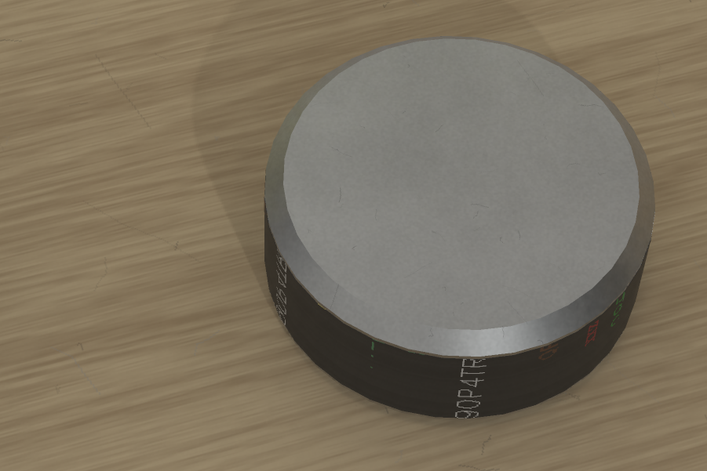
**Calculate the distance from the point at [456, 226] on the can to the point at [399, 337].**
0.029 m

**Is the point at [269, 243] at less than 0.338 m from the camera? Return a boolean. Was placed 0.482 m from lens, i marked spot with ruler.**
false

